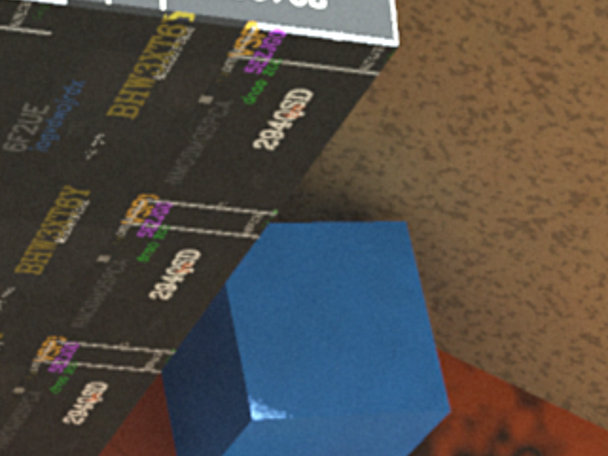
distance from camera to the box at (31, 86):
407 mm
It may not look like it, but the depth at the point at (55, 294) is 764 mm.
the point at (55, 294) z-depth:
764 mm
